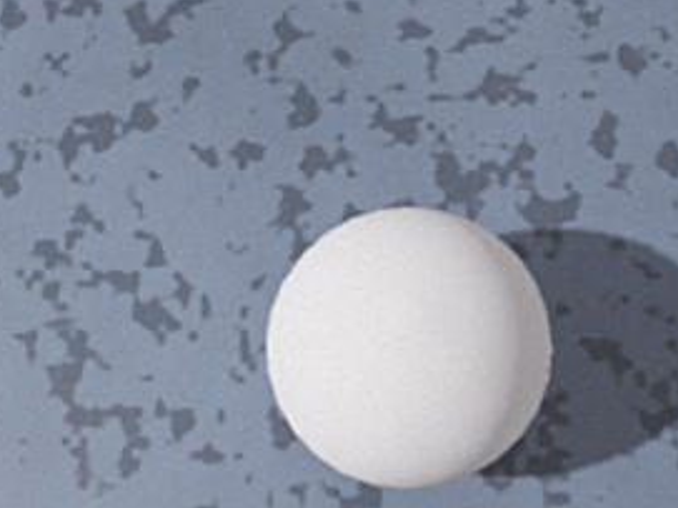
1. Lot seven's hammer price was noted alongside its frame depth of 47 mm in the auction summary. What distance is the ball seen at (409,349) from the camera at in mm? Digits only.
129
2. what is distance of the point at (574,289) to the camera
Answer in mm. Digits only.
175
